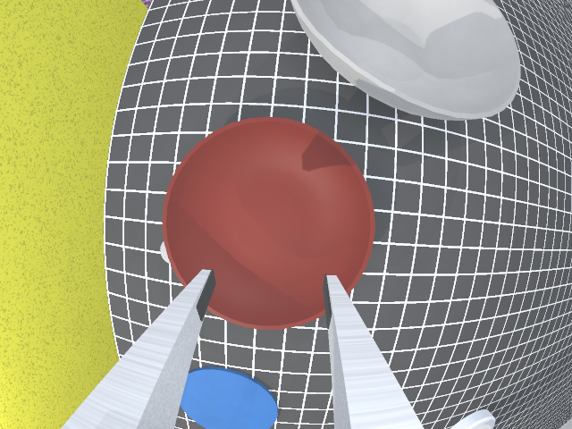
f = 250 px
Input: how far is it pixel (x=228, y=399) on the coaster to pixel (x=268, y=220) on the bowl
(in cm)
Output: It's about 17.5 cm.
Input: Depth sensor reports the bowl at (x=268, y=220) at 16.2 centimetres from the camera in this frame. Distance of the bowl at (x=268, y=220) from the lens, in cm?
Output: It's 16.2 cm, as stated.
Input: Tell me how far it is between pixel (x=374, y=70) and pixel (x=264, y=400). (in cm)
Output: It comes to 27.8 cm.
